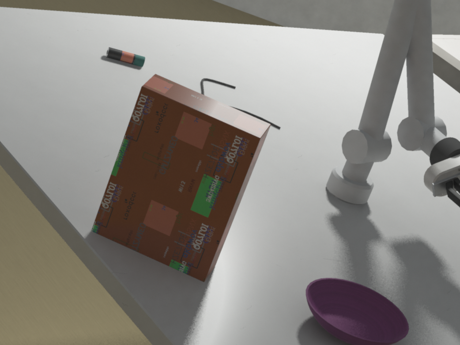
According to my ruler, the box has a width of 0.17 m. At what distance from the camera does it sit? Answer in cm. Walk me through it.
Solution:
Real size ≈ 17.0 cm (given)
Edge pixels: (118, 153), (240, 201)
Apparent size = sqrt((240 - 118)^2 + (201 - 153)^2) = 131 px
Focal length ≈ 1550 px
Depth = focal length * real size / apparent size = 1550 * 17.0 / 131 = 201.1 cm
